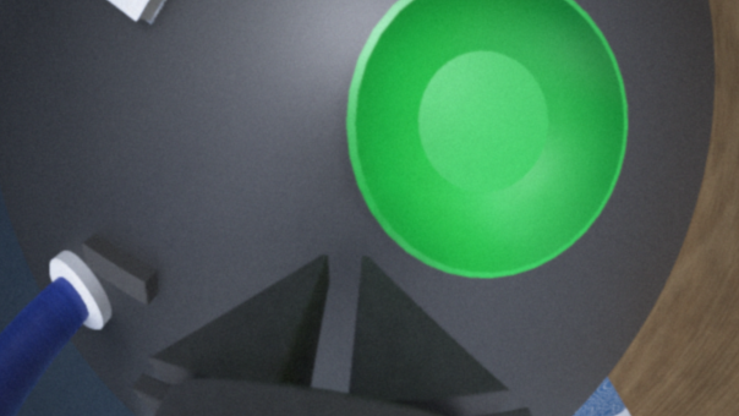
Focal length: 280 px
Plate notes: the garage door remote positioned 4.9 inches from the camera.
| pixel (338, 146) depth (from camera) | 5 inches |
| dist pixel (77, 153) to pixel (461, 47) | 11 inches |
